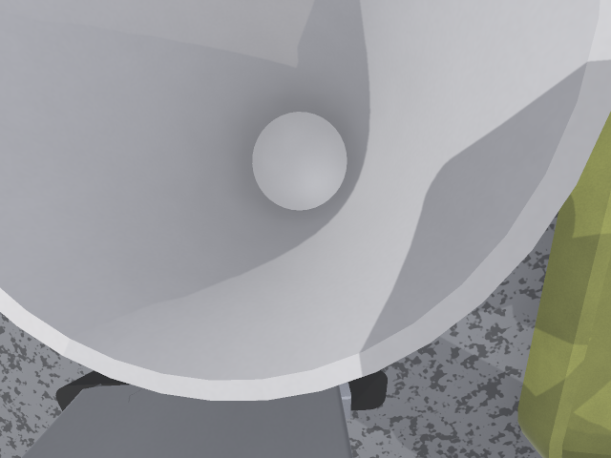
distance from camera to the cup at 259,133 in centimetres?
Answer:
12 centimeters
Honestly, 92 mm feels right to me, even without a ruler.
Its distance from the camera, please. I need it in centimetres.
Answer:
12 centimeters
